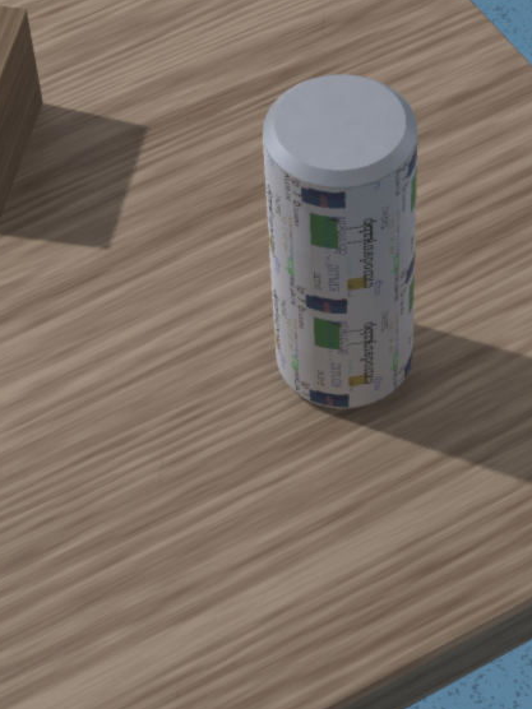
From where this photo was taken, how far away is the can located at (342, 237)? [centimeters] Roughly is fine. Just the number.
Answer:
72
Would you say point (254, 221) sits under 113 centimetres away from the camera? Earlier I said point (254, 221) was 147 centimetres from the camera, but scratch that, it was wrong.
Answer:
yes
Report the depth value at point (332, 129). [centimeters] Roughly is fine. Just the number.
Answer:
71
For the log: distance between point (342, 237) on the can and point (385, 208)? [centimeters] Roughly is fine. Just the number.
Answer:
2
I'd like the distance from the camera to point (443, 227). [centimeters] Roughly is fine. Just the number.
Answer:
86
